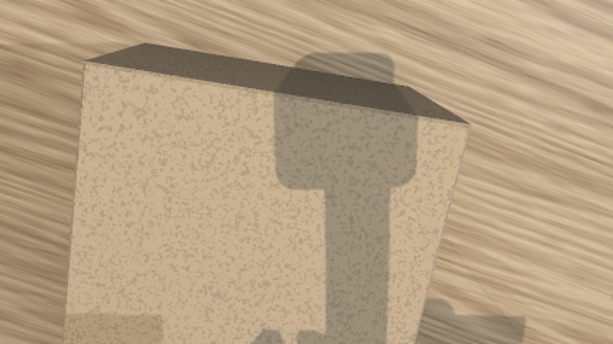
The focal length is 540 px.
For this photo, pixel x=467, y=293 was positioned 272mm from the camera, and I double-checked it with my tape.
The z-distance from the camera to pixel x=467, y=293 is 272mm.
